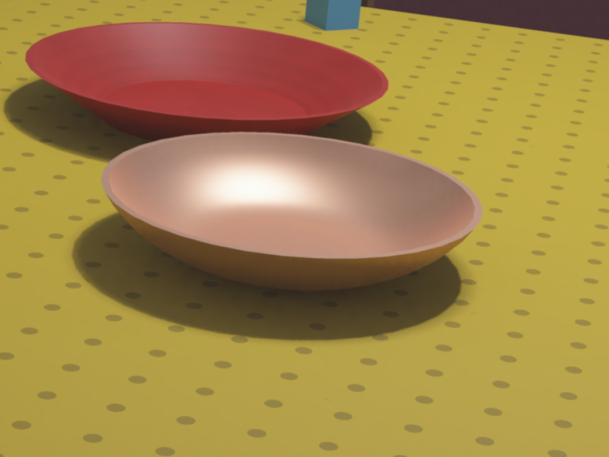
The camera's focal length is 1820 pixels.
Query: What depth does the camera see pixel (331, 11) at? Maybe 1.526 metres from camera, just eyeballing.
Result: I'd estimate 1.068 metres.
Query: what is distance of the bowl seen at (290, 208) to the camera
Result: I'd estimate 0.749 metres.
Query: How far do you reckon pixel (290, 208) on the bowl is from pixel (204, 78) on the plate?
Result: That's roughly 0.197 metres.
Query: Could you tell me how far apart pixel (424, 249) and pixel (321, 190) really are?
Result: Roughly 0.115 metres.
